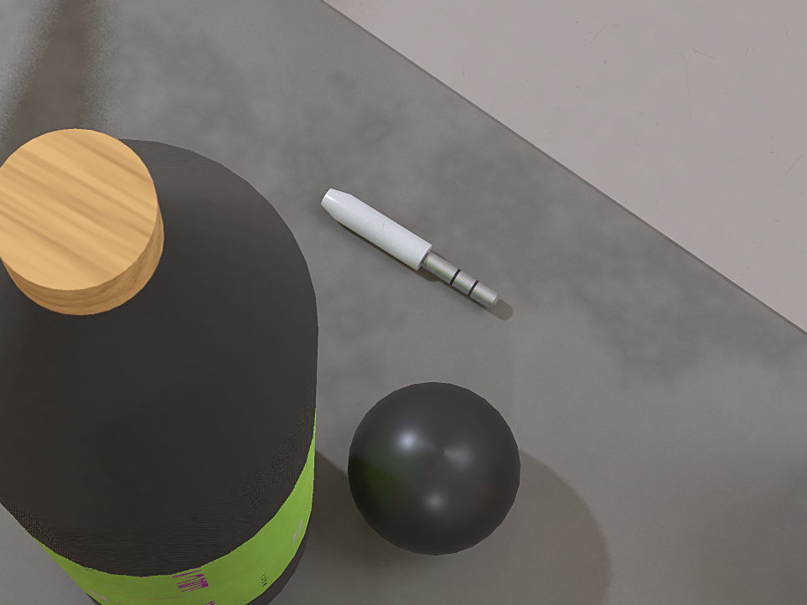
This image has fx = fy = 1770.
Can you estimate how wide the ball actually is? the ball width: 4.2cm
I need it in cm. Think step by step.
Physical span = 4.2 cm (as stated)
No estimate is needed, so the answer is 4.2 cm.
